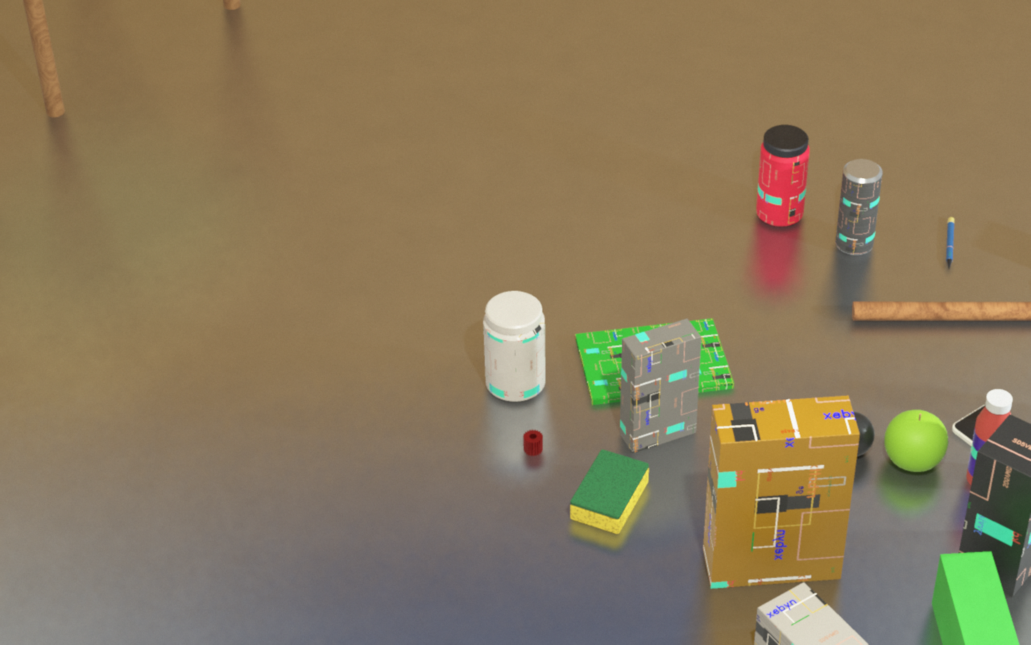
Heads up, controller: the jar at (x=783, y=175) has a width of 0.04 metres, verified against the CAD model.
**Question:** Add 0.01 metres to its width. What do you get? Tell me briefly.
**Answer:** It works out to 0.05 metres.

